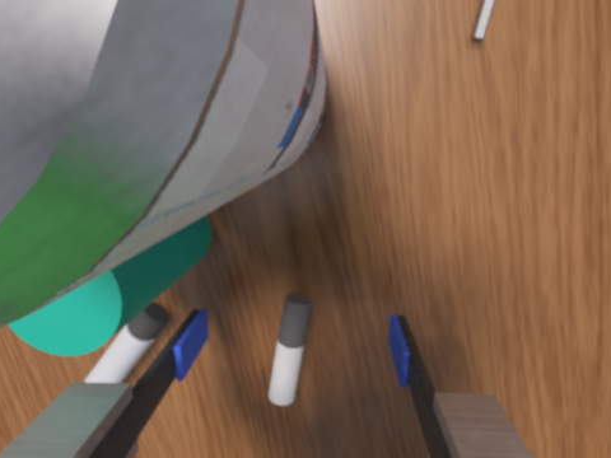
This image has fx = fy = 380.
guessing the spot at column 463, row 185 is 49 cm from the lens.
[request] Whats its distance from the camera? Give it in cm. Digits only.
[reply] 13.7
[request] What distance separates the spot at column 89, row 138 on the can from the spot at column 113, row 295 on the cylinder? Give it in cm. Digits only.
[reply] 7.7
